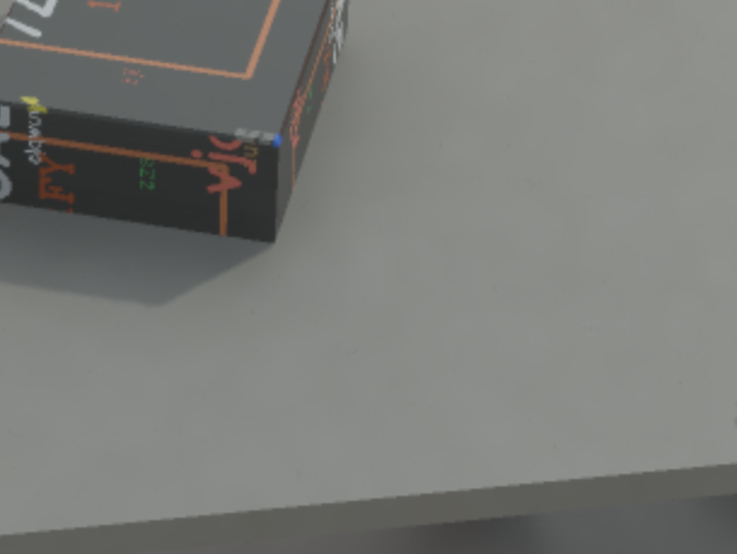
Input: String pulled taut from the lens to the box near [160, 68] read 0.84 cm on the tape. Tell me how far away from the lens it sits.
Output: About 0.837m, going by the photo. Is 0.84 cm a typo?
